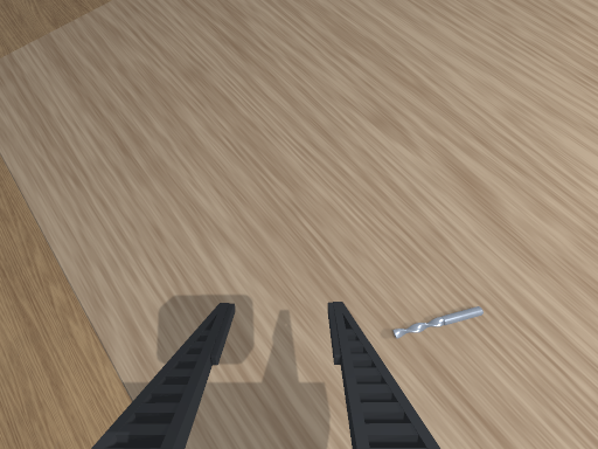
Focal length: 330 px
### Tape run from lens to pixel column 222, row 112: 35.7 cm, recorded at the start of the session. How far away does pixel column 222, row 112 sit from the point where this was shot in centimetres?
35.7 cm.

